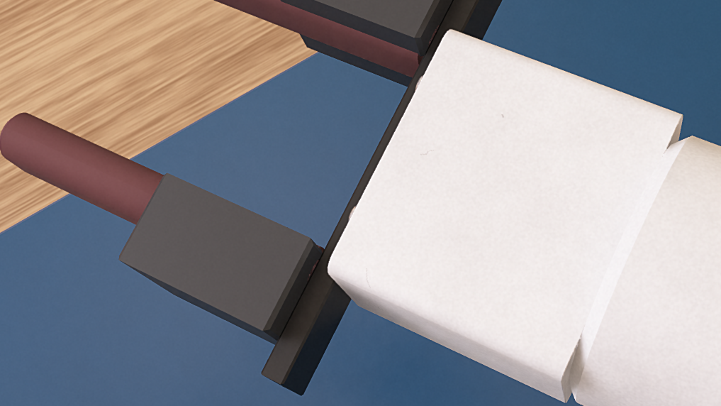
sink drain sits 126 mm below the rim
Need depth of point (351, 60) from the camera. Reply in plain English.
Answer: The camera is separated from point (351, 60) by 292 mm.
